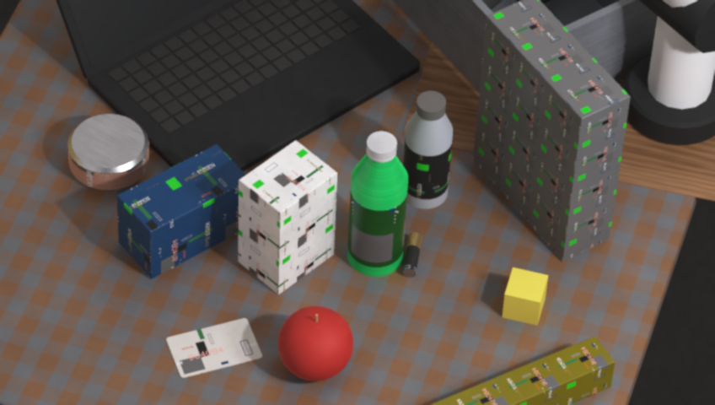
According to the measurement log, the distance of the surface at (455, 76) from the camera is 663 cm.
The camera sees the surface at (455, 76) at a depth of 663 cm.
